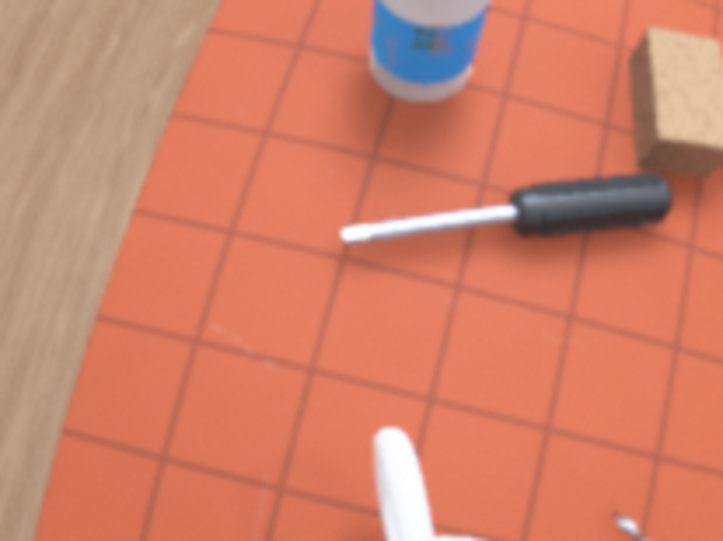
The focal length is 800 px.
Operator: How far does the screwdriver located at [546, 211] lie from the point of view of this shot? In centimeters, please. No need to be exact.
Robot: 32 cm
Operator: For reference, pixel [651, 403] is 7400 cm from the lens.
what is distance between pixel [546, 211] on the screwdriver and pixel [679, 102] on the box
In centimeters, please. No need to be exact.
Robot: 8 cm
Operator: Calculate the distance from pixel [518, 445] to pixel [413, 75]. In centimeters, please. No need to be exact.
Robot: 16 cm
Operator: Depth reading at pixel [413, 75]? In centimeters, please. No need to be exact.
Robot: 34 cm
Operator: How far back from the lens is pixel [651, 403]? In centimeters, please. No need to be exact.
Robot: 7400 cm can't be right. It looks like about 32 cm.
